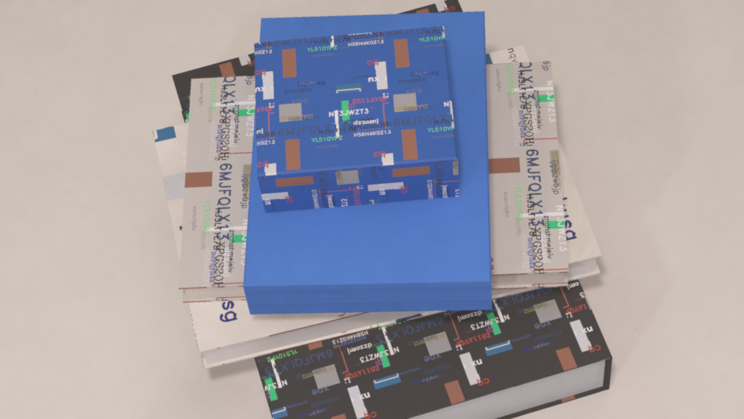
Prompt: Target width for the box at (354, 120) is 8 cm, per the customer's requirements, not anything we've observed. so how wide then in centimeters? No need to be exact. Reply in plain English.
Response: About 9 cm.

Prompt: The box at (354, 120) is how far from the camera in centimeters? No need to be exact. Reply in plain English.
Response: 76 cm or so.

